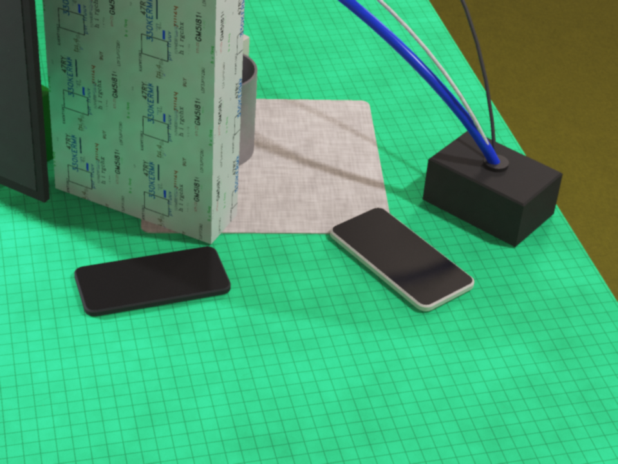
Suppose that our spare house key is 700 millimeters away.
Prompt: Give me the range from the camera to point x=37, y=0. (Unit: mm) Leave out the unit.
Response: 1798

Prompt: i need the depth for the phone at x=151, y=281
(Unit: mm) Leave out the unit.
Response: 1353

